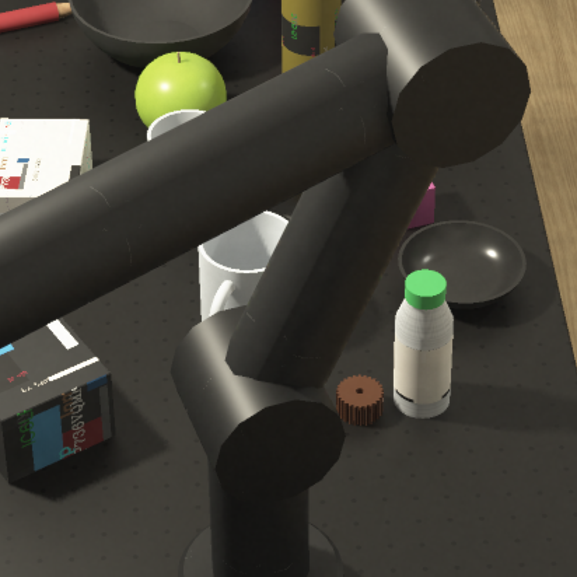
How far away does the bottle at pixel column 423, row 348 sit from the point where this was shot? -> about 164 centimeters
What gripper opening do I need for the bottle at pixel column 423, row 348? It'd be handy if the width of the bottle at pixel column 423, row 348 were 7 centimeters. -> about 4 centimeters
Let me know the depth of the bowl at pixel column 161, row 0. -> about 213 centimeters
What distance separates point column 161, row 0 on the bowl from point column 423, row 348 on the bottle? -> about 60 centimeters
